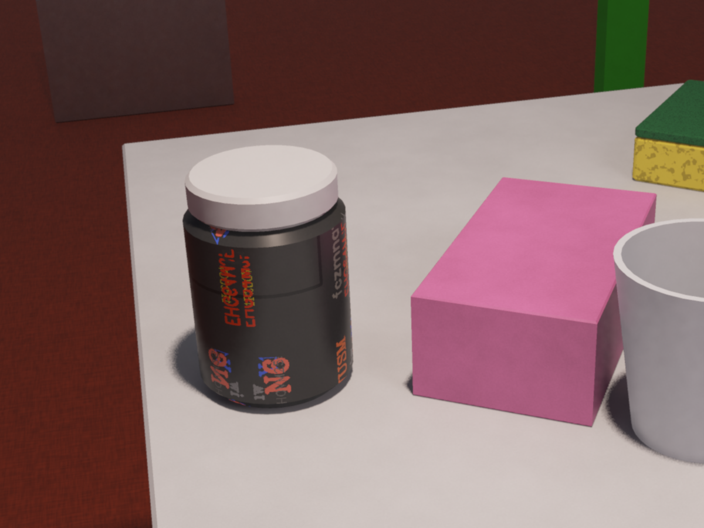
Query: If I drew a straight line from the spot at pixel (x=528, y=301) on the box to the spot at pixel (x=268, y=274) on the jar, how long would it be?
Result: 109 millimetres
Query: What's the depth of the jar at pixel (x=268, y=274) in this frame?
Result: 492 millimetres
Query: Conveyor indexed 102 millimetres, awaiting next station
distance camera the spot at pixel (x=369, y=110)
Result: 2869 millimetres
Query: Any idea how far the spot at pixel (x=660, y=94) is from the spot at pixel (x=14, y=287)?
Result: 1462 millimetres
